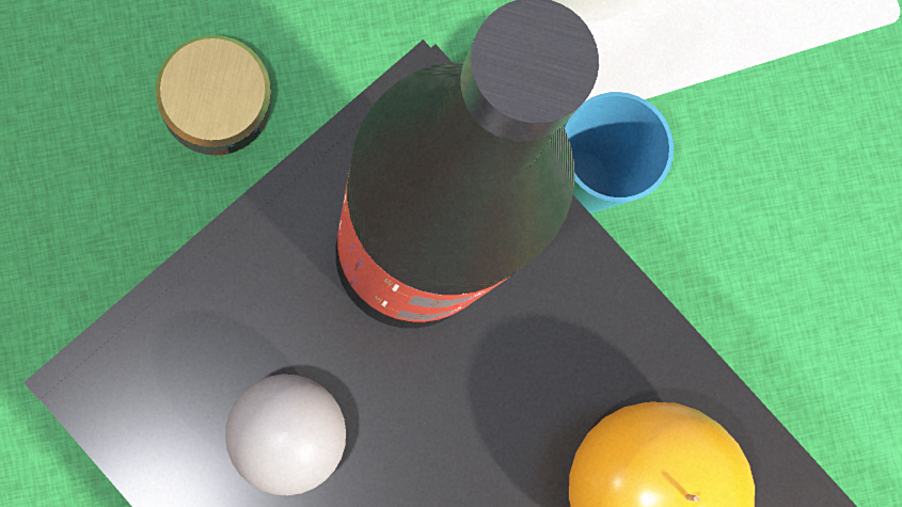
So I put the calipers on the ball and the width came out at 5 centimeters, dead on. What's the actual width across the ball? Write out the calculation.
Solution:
True size = 5.0 cm, as given
Answer: 5.0 cm
